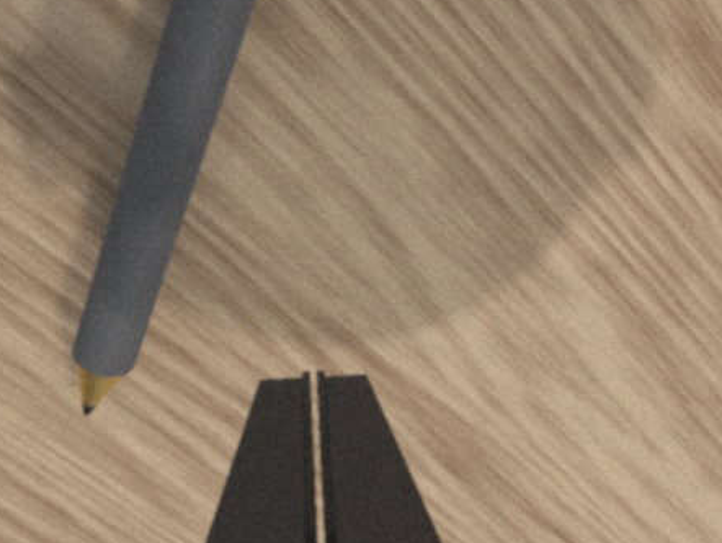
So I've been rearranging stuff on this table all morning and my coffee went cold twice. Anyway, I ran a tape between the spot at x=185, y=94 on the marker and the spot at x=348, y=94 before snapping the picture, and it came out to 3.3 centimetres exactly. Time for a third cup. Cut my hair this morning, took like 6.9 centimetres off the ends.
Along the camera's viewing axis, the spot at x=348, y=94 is 15.4 centimetres out.
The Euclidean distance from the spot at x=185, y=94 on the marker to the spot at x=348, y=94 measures 3.3 centimetres.
